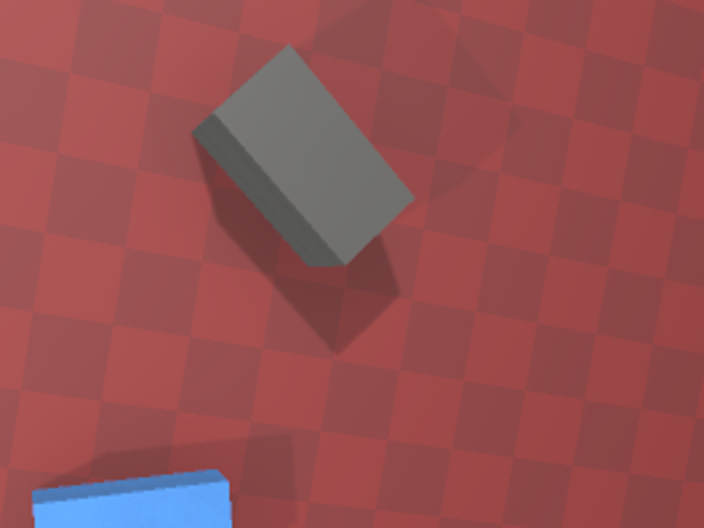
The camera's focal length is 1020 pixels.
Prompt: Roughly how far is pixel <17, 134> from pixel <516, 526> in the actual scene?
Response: About 26.5 centimeters.

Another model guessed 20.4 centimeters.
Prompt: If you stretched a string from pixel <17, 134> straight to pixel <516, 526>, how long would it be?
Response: About 26.5 centimeters.

